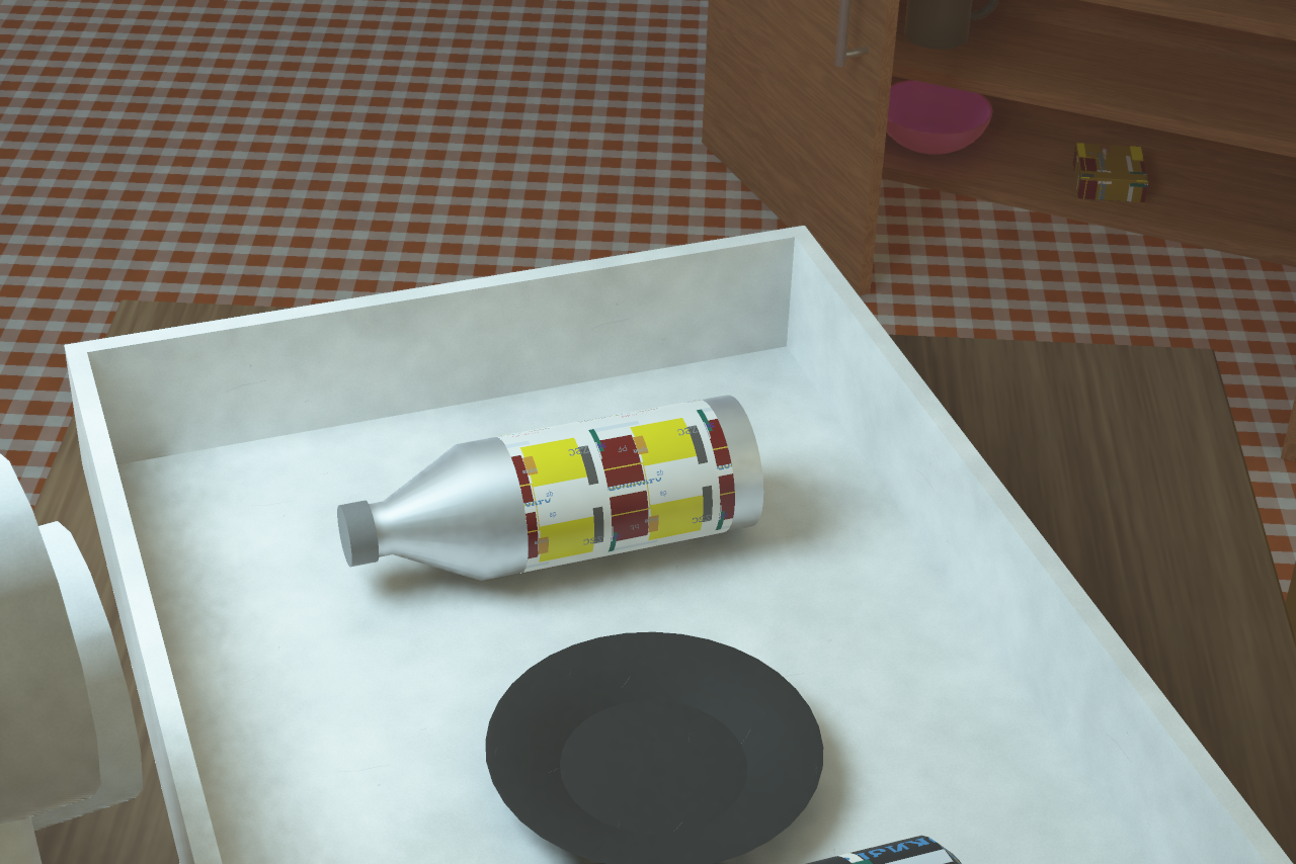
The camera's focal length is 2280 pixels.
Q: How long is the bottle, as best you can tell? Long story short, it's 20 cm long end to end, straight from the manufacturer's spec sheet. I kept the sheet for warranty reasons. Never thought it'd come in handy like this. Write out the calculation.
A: Actual size: about 20.0 cm, as given
No estimate is needed, so the answer is 20.0 cm.
